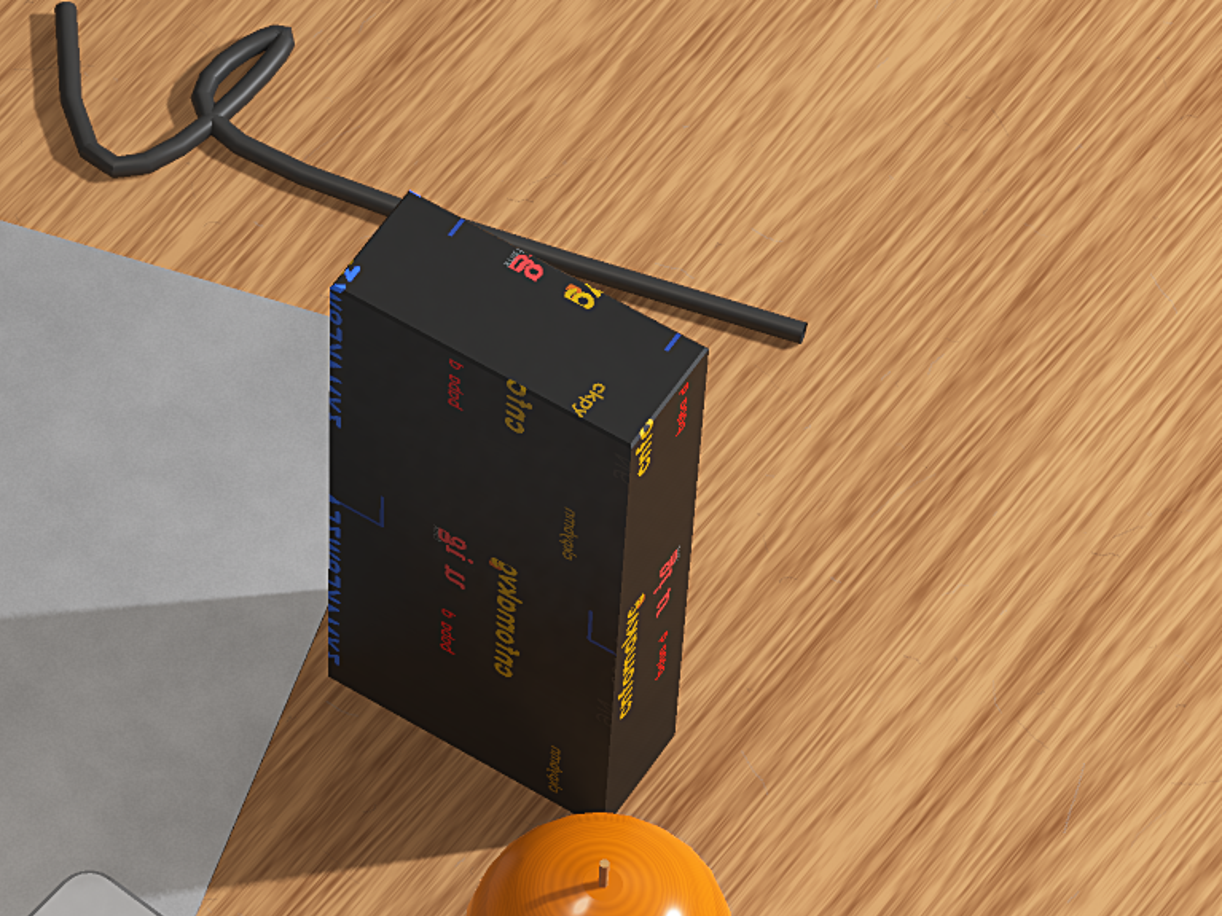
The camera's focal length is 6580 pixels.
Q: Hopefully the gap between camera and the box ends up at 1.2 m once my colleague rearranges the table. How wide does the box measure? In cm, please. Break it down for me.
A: Depth ≈ 170.3 cm
Edges: (328, 488), (693, 520)
Span in the image = √((693 - 328)² + (520 - 488)²) = 366 px
Real span = depth × span in the image / focal length = 170.3 × 366 / 6580 = 9.5 cm
